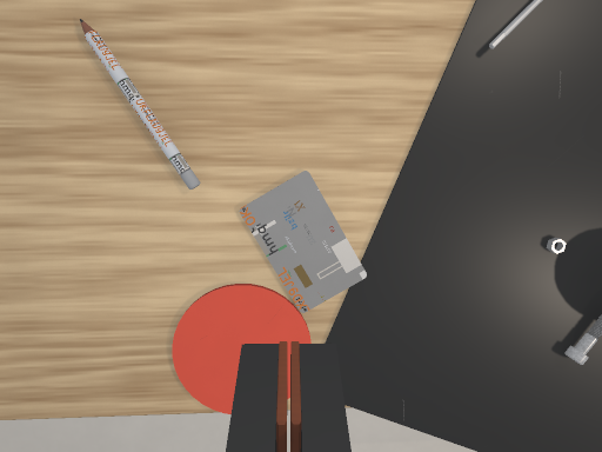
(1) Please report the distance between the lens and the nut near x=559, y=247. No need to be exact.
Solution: 26 cm.
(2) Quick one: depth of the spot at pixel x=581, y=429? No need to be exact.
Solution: 28 cm.
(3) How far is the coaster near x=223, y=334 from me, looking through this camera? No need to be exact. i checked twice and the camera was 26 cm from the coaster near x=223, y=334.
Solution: 26 cm.
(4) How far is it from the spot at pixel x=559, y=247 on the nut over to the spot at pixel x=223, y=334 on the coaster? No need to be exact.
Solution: 25 cm.
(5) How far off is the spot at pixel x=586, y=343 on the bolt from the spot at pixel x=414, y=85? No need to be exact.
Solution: 22 cm.
